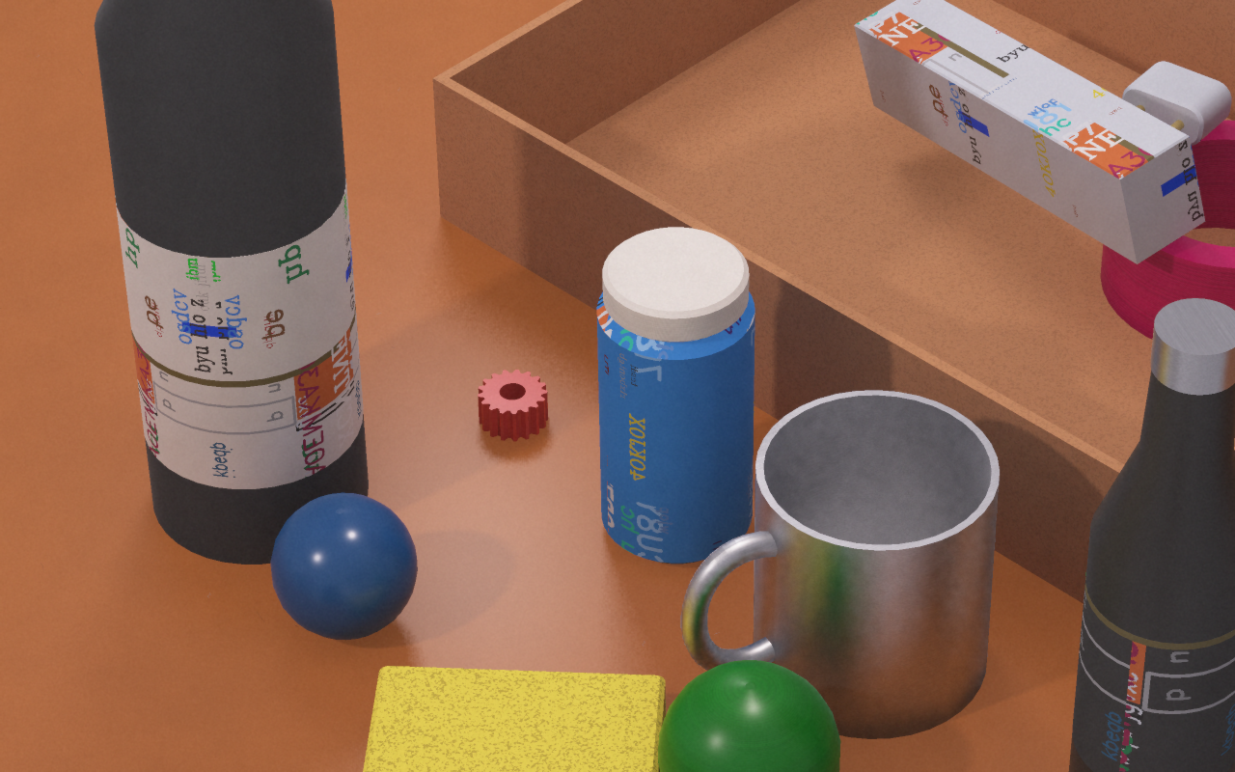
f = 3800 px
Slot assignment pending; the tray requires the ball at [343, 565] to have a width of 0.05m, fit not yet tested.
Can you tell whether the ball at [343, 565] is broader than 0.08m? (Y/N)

N

